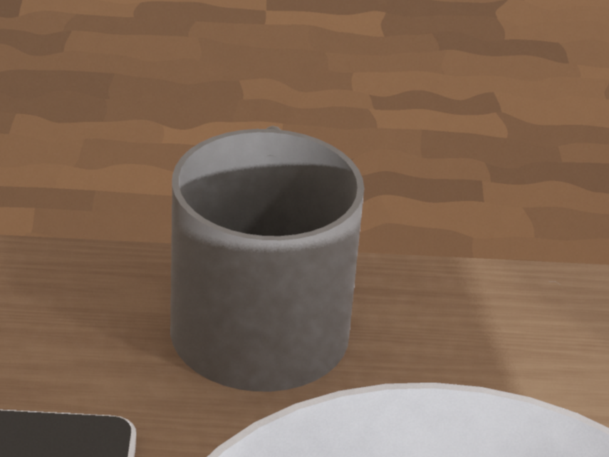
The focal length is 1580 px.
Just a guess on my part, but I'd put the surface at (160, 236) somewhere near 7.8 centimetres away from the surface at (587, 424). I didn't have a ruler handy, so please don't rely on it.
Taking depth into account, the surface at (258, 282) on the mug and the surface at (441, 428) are 14.1 centimetres apart.
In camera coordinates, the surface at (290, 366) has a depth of 72.4 centimetres.
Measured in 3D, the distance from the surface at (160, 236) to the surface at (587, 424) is 135.5 centimetres.
